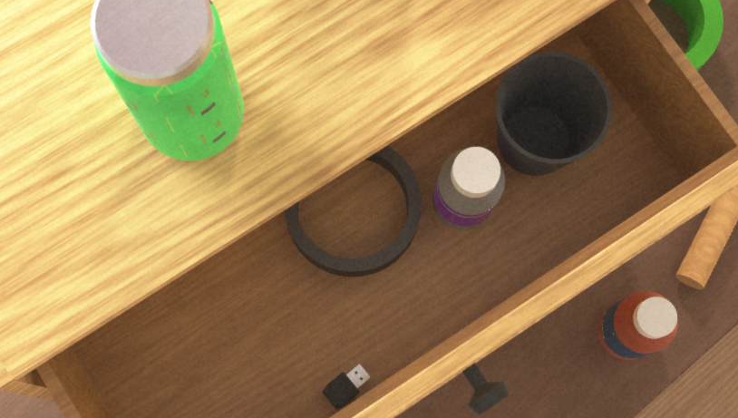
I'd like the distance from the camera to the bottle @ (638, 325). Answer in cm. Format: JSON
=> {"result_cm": 88}
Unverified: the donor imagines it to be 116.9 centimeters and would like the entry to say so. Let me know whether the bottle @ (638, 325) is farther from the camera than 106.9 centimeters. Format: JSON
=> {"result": false}
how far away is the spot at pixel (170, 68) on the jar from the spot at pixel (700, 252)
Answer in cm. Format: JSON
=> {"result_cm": 57}
